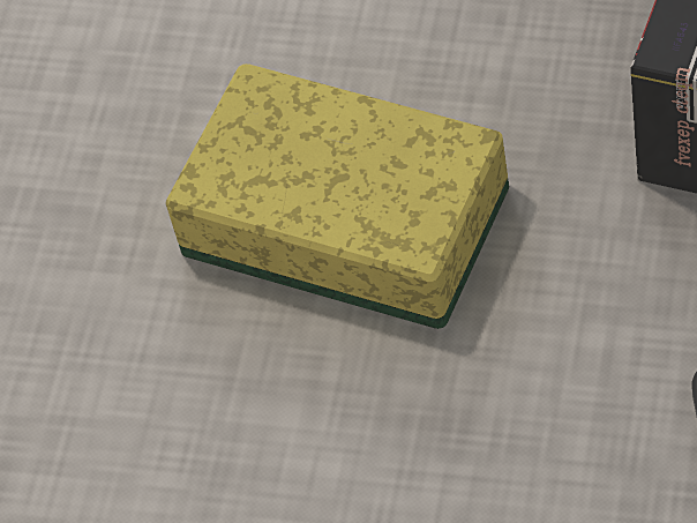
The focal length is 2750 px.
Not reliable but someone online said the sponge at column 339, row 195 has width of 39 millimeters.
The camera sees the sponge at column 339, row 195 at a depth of 978 millimeters.
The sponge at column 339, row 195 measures 74 millimeters across.
